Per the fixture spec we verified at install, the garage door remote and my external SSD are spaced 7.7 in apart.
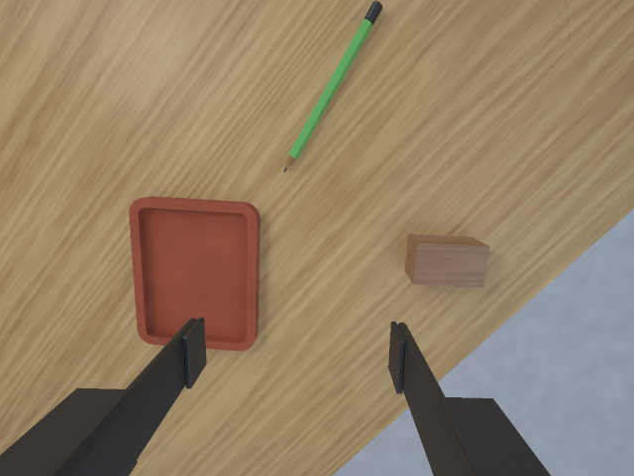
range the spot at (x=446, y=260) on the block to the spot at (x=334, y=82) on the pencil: 5.6 in
